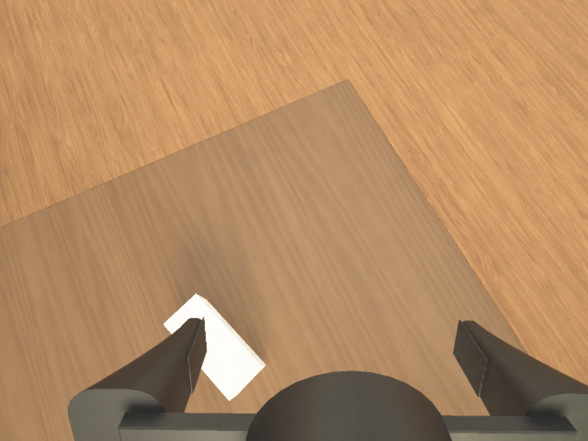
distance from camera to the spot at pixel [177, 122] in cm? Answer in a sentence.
The spot at pixel [177, 122] has a depth from the camera of 127.5 centimeters.
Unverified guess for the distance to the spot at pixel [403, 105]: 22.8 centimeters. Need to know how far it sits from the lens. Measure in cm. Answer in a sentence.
Relative to the camera, the spot at pixel [403, 105] sits at a depth of 129.2 centimeters.
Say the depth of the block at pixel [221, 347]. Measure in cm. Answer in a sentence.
The camera sees the block at pixel [221, 347] at a depth of 33.6 centimeters.
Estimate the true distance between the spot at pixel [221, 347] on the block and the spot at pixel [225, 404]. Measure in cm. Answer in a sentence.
The vector from the spot at pixel [221, 347] on the block to the spot at pixel [225, 404] has a length of 6.7 centimeters.
